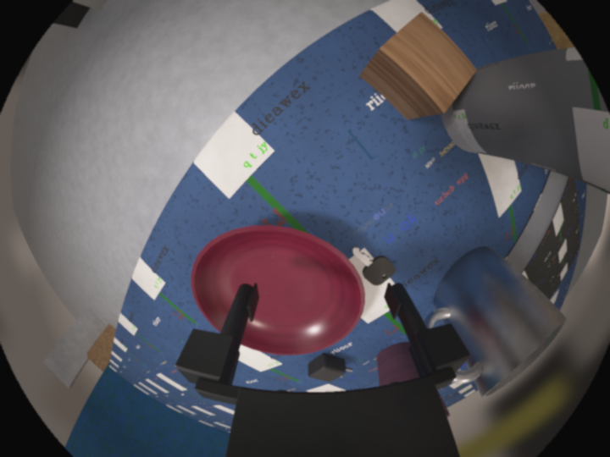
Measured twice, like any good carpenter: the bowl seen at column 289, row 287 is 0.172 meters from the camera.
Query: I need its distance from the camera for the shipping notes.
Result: 0.172 meters
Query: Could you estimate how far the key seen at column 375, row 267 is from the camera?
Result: 0.163 meters
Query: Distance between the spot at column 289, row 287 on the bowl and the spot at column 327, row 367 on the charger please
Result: 0.123 meters
